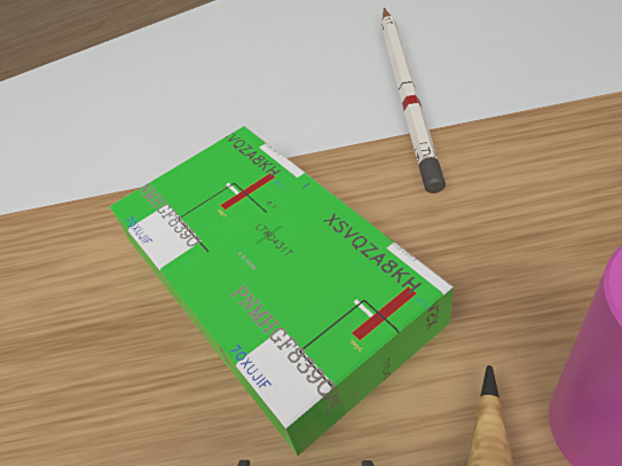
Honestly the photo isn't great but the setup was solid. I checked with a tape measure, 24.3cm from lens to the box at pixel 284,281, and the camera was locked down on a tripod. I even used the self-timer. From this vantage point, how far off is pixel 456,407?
23cm.
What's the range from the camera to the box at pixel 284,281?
24.3cm.
